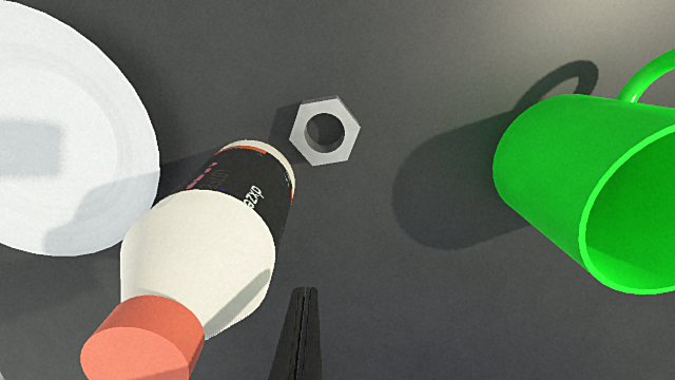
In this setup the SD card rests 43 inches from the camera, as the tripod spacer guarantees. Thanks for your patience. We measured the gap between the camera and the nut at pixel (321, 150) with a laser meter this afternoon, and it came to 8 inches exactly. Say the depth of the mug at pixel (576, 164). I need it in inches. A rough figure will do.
6 inches

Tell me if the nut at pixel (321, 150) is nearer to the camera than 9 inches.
yes

